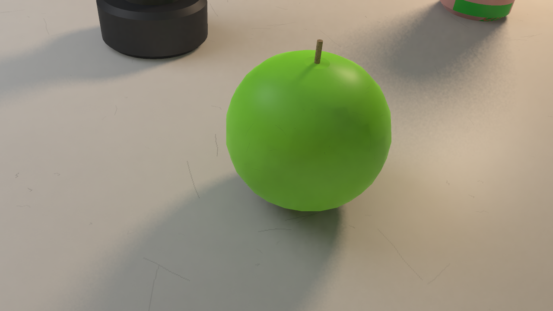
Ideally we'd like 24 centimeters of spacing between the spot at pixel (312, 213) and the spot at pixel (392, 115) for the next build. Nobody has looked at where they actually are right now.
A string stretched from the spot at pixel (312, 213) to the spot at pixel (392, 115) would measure 10.9 centimeters.
